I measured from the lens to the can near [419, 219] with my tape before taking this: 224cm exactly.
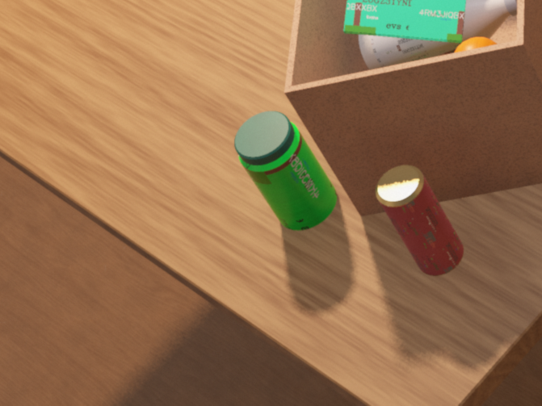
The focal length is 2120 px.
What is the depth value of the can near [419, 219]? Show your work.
Depth = 224.0 cm (from the question)
So the depth is 224.0 cm.
